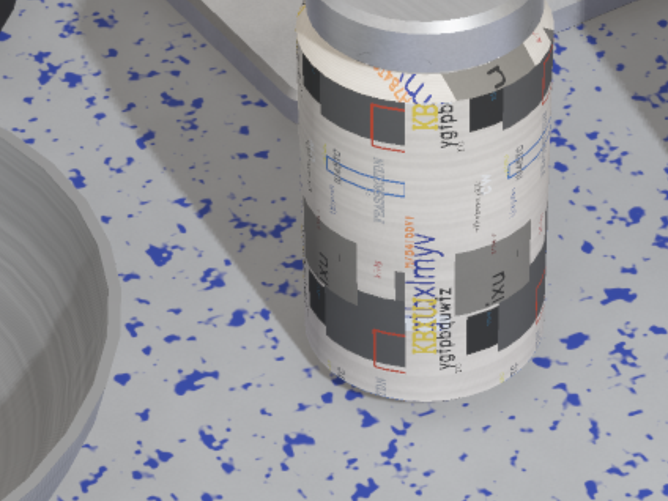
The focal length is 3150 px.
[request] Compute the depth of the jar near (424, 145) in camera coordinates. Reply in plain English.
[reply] 734 mm or so.
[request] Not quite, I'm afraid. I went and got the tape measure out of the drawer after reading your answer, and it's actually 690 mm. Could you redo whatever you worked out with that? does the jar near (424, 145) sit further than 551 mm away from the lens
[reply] Yes
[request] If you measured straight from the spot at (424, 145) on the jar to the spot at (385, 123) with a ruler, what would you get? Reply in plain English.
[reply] I get 10 mm.
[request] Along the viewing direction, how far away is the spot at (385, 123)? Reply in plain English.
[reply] The depth is 688 mm.
